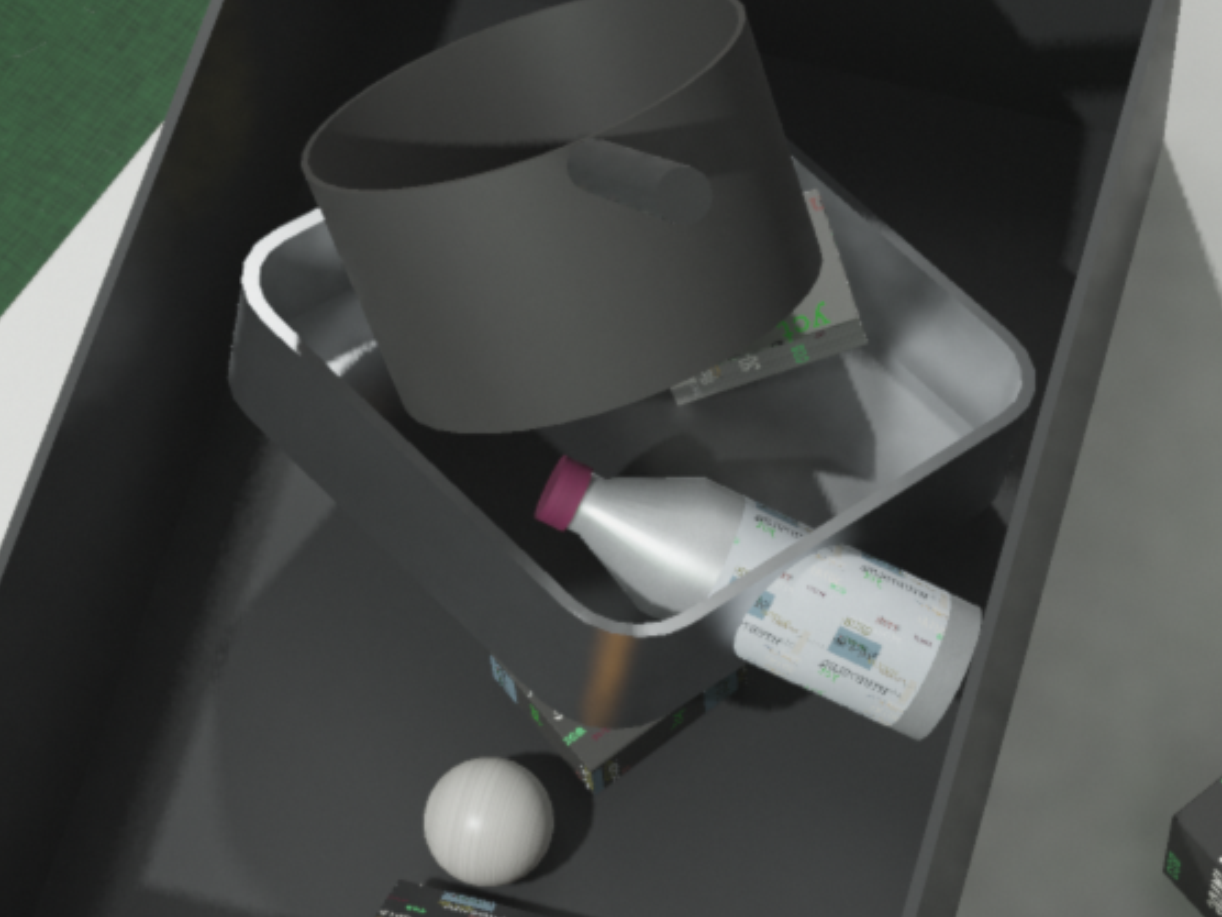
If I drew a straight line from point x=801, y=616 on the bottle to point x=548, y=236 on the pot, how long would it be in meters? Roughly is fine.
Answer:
about 0.2 m
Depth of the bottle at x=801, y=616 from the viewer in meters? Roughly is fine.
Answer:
about 1.9 m
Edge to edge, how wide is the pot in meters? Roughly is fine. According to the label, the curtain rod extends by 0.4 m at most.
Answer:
about 0.2 m
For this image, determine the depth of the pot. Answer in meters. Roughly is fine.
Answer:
about 1.8 m
